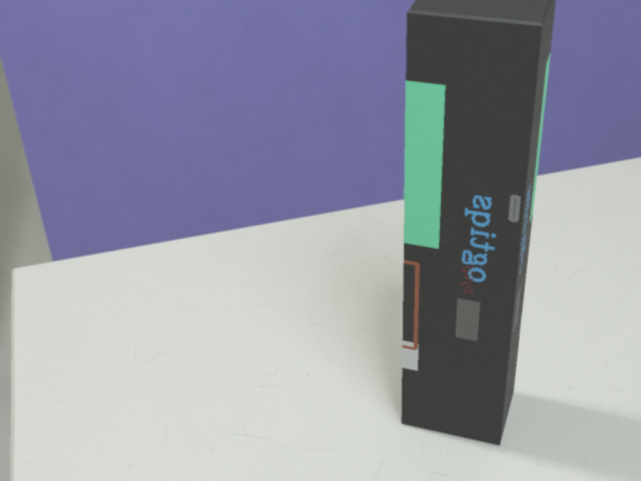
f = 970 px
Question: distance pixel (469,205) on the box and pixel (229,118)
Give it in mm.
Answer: Between pixel (469,205) on the box and pixel (229,118), the distance is 515 millimetres.

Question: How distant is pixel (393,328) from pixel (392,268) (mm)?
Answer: The 3D distance between pixel (392,268) and pixel (393,328) comes to 48 millimetres.

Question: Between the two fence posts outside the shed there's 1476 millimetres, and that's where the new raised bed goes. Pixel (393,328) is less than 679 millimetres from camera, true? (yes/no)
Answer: Yes.

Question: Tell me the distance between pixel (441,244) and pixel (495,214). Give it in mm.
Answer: From pixel (441,244) to pixel (495,214) it is 25 millimetres.

